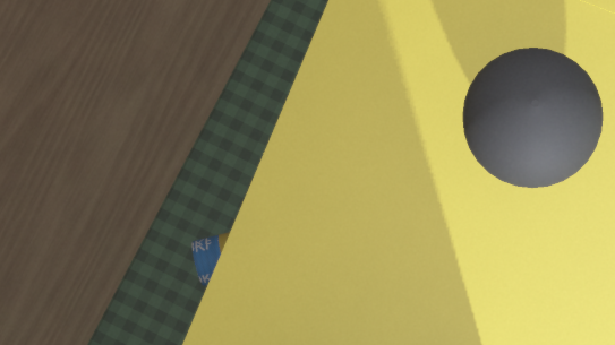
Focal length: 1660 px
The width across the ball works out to 0.043 meters.
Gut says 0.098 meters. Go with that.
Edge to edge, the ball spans 0.043 meters.
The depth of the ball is 0.5 meters.
